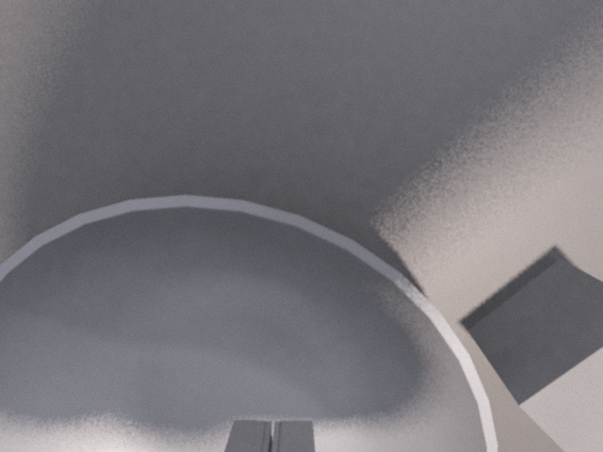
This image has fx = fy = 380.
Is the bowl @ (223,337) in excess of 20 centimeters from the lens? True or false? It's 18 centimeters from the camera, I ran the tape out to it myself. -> false
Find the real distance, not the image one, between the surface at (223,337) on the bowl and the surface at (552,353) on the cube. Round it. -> 13 centimeters
